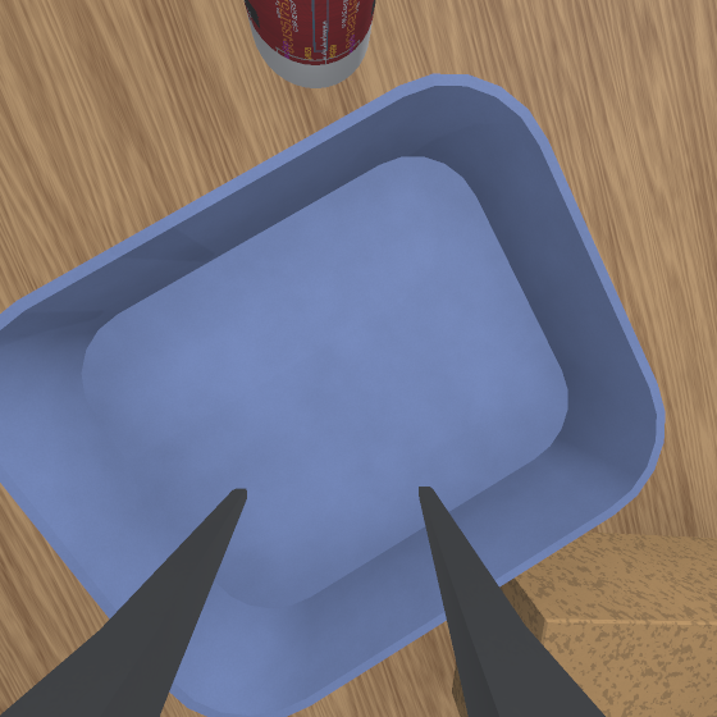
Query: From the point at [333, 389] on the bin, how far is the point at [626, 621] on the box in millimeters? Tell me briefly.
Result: About 153 mm.
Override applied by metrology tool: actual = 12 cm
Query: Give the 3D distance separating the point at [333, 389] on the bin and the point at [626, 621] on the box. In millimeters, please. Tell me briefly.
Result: Using the given value, 120 mm.
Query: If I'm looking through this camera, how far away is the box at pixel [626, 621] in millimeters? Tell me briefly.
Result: The depth is 108 mm.
